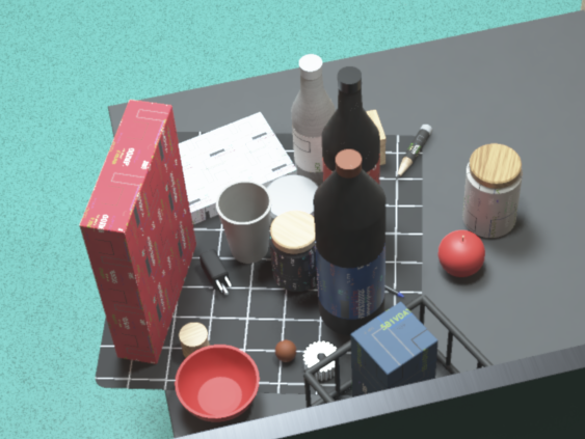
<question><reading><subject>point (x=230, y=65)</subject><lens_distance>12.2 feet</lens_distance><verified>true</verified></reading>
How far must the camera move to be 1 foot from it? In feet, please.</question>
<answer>11.2 feet</answer>
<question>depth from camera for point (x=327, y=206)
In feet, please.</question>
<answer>6.4 feet</answer>
